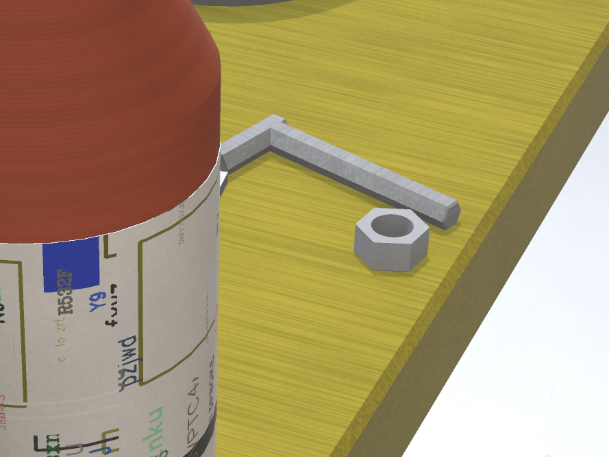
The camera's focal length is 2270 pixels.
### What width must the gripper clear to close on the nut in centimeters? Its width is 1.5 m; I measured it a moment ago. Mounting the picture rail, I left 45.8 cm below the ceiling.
About 1.5 cm, going by the photo. Is 1.5 m a typo?

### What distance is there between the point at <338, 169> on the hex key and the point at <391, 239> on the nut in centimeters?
About 3.3 cm.

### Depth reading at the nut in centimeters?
About 44.7 cm.

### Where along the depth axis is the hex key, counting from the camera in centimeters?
About 47.6 cm.

